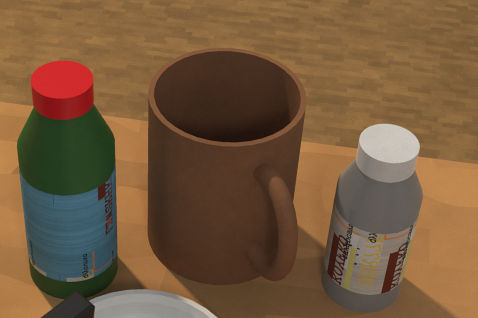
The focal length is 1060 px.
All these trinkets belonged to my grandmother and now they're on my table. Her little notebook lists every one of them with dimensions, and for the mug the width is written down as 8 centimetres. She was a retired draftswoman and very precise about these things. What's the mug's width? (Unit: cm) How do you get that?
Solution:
Actual span = 8.0 cm (from the question)
So the width is 8.0 cm.
